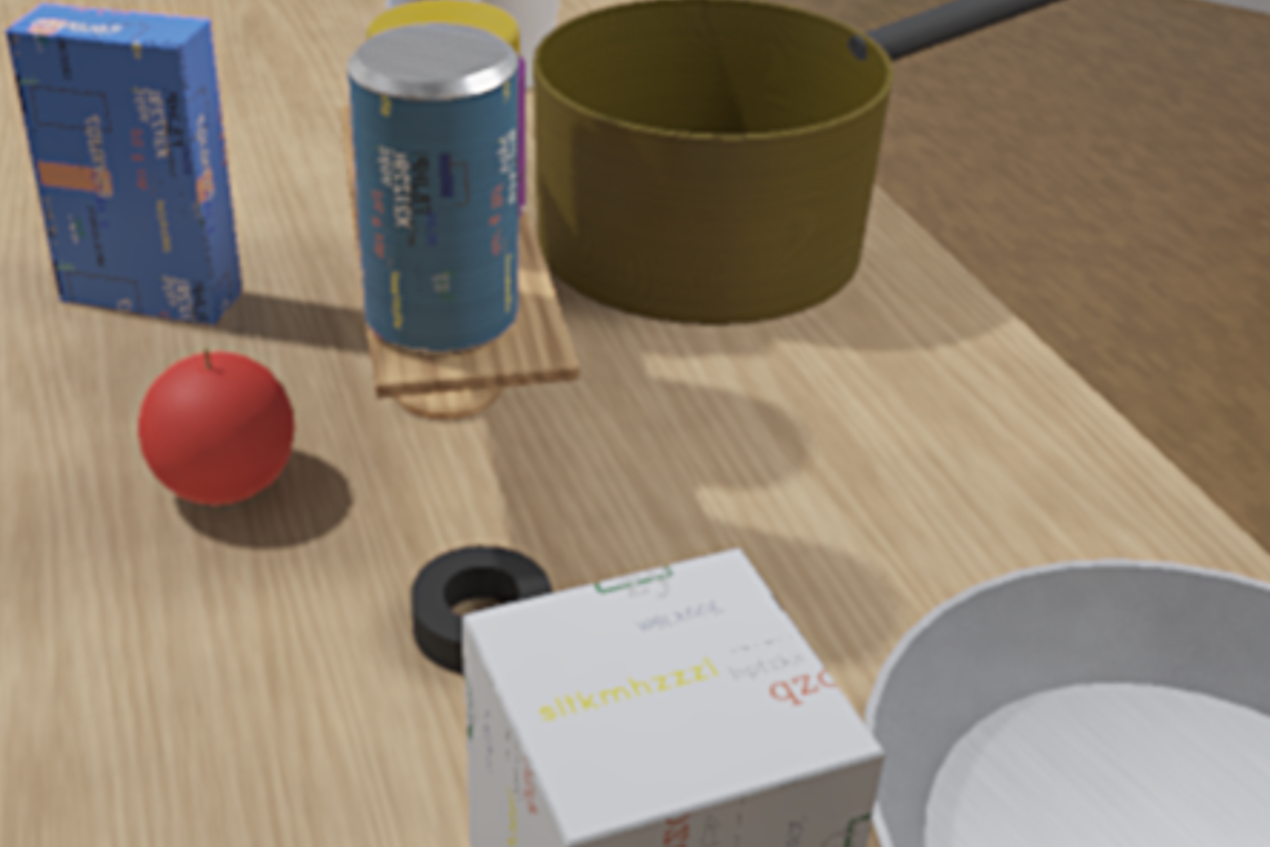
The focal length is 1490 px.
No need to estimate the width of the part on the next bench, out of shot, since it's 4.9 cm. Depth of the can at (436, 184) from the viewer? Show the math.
True span ≈ 6.3 cm
Endpoints: (356, 188), (516, 188)
Span in the image = 516 - 356 = 160 px
Distance = focal length · true span / span in the image = 1490 · 6.3 / 160 = 58.7 cm
